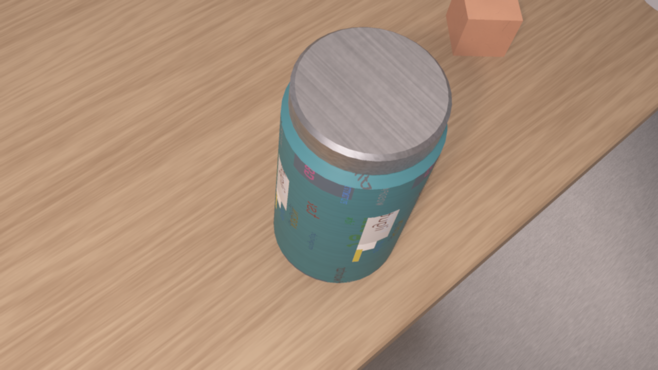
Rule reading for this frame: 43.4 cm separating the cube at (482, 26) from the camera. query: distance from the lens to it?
43.4 cm
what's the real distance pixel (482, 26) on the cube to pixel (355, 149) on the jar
22.6 cm
